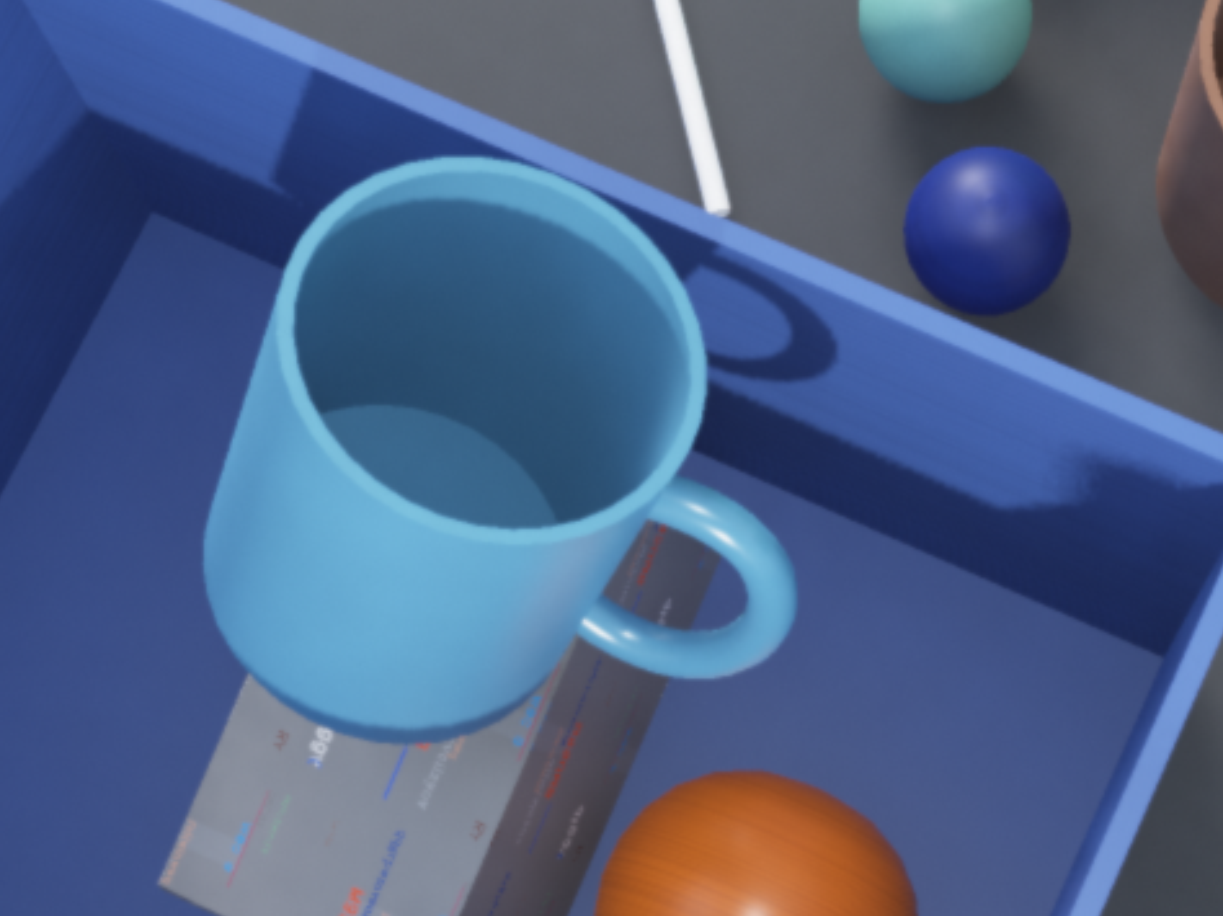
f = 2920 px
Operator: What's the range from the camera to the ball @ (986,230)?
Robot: about 727 mm
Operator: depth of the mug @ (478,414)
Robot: about 644 mm
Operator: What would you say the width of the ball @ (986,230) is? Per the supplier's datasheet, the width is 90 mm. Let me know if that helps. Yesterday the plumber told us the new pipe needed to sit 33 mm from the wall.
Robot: 90 mm
